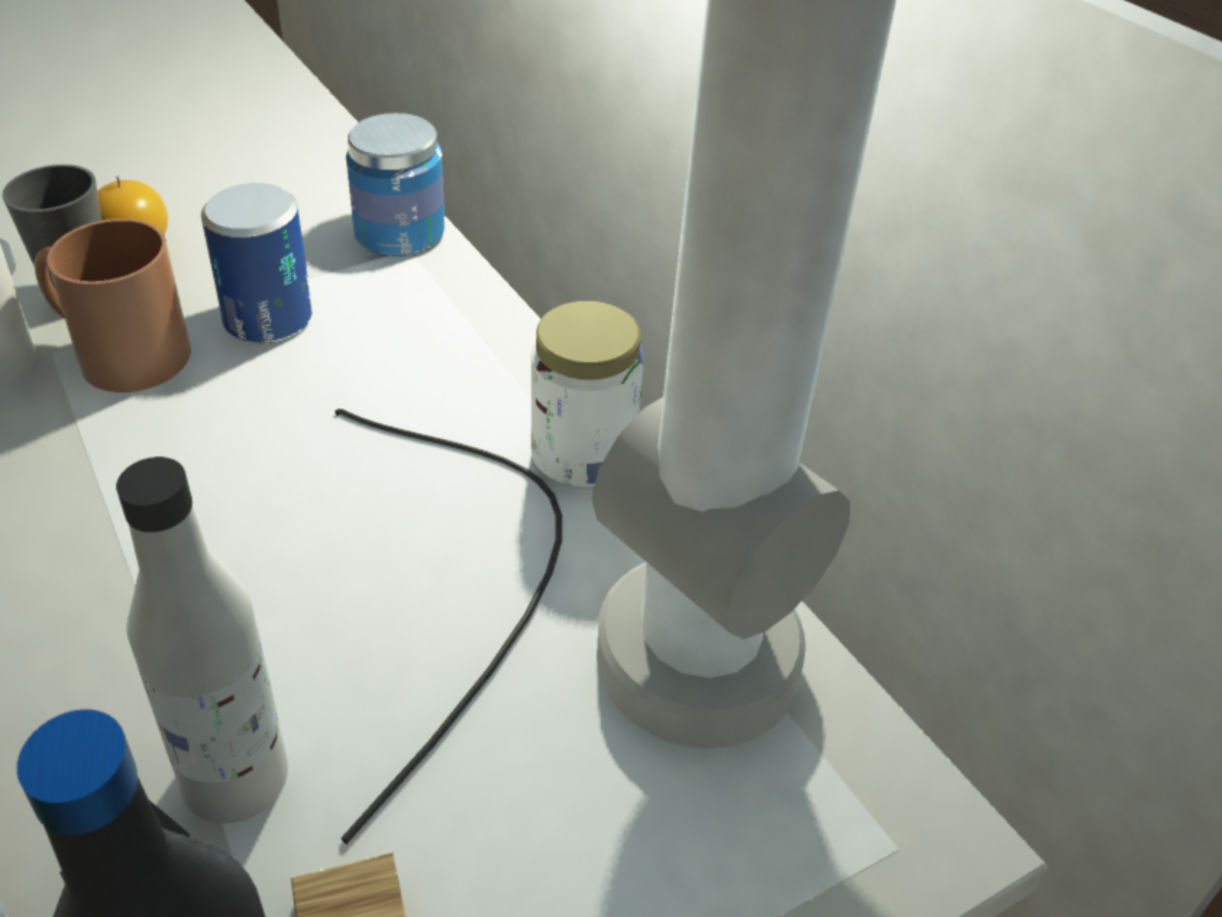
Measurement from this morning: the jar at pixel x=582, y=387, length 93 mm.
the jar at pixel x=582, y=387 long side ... 93 mm.
